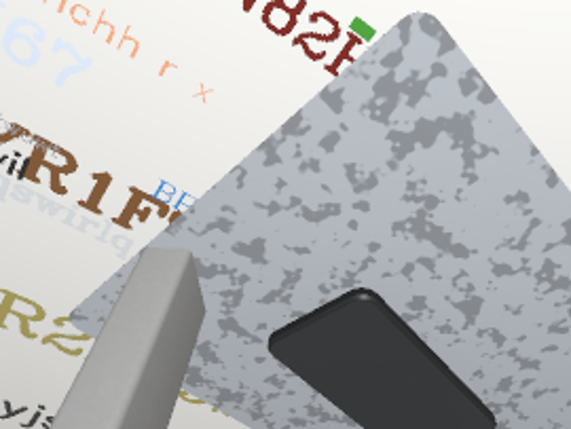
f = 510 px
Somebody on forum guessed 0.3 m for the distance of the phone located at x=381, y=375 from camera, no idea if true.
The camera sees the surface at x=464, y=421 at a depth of 0.297 m.
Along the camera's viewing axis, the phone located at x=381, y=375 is 0.279 m out.
